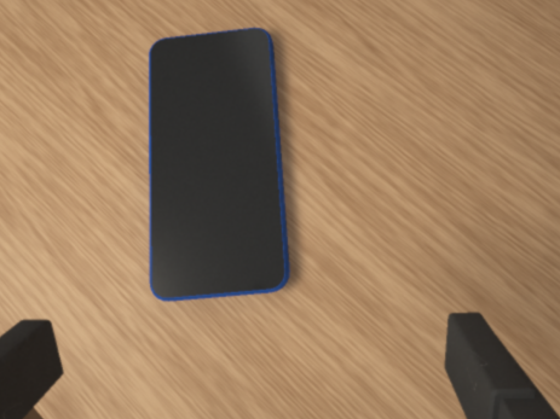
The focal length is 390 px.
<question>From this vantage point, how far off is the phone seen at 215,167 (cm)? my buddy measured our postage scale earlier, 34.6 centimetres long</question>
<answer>~22.4 centimetres</answer>
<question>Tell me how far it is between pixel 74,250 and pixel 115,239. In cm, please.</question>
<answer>~2.5 centimetres</answer>
